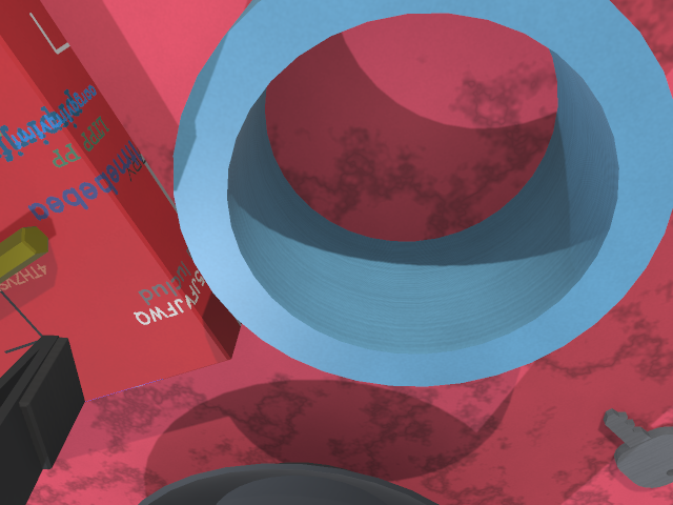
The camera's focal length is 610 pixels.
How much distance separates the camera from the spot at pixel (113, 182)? 0.15 meters
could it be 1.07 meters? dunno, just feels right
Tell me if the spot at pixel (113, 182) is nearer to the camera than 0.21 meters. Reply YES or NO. YES
